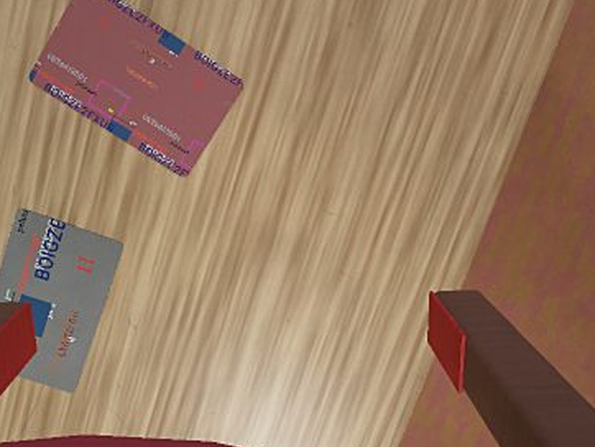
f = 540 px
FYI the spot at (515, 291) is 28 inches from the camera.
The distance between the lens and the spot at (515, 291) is 28 inches.
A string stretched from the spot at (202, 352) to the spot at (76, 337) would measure 2 inches.
